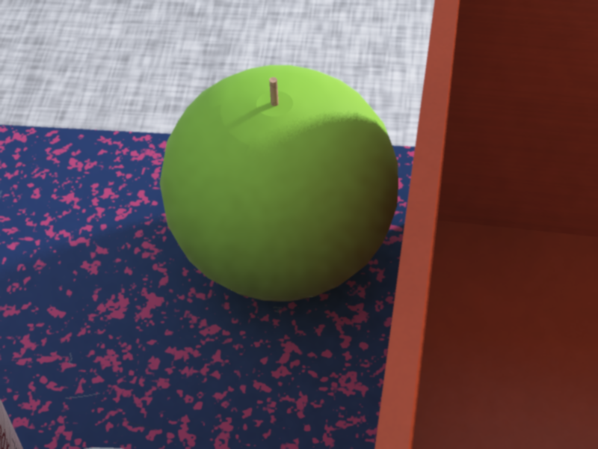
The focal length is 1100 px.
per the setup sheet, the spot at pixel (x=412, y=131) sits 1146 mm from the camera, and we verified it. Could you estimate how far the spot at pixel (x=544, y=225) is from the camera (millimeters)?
Roughly 342 mm.
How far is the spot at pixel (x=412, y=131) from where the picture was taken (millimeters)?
1146 mm.
